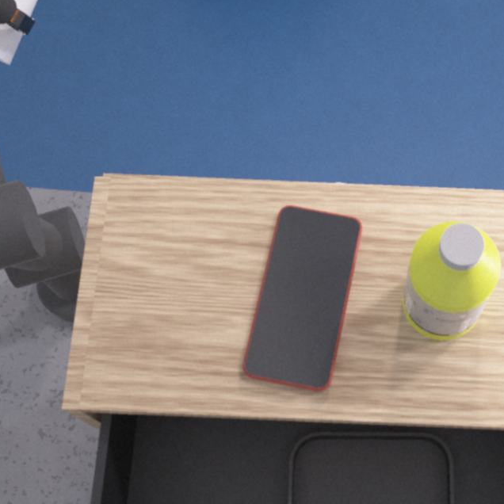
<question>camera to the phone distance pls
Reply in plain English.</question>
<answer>Roughly 792 millimetres from the viewpoint.</answer>
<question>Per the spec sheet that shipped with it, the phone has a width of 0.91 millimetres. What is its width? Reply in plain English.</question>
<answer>Roughly 72 millimetres. The 0.91 millimetres figure must have the wrong number or unit.</answer>
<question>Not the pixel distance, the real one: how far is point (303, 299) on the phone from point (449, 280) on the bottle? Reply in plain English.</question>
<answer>Just about 159 millimetres.</answer>
